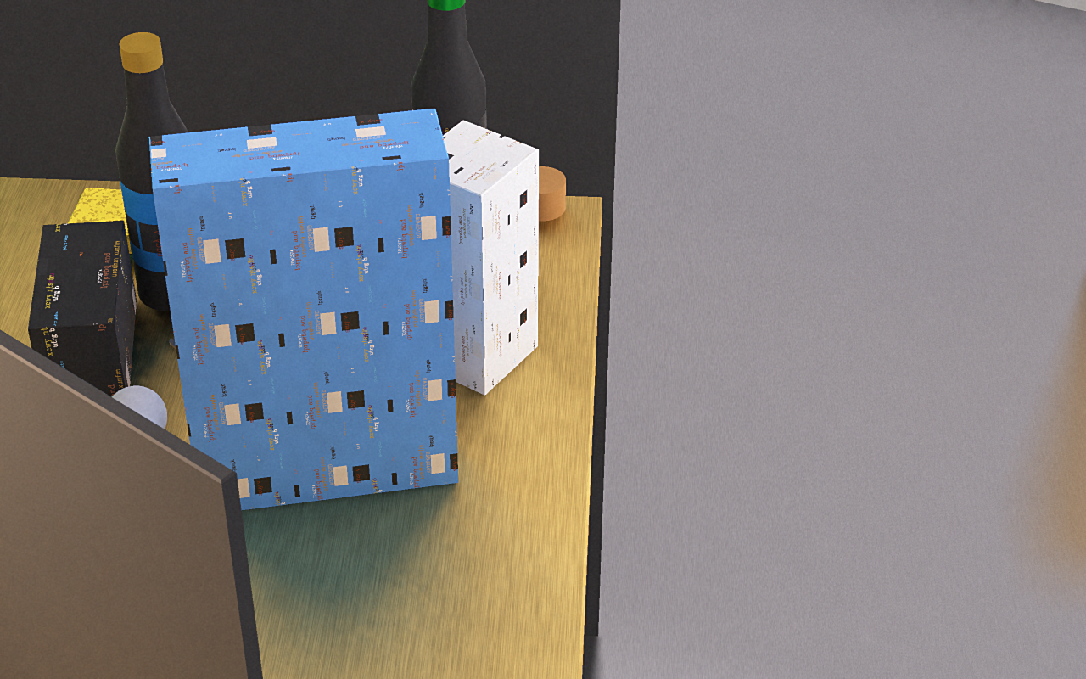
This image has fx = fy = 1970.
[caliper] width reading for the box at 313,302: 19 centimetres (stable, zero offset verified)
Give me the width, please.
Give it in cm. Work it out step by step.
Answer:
Actual size = 19.0 cm (your figure)
Answer: 19.0 cm
